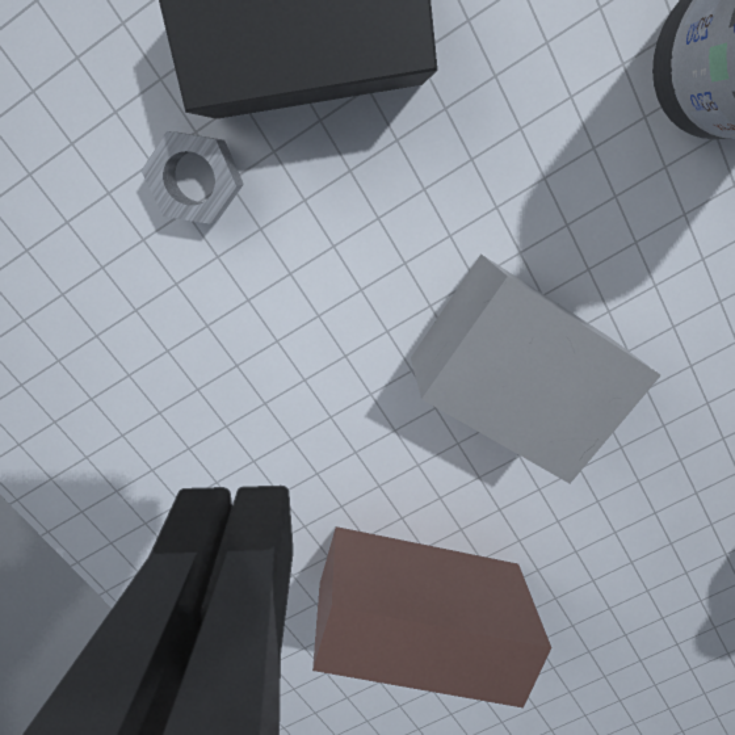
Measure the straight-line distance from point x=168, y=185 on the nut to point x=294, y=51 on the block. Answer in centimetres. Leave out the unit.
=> 7.9
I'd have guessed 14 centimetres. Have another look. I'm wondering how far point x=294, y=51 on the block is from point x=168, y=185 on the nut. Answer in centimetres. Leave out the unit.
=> 7.9
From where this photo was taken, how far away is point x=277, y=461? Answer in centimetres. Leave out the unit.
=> 29.4
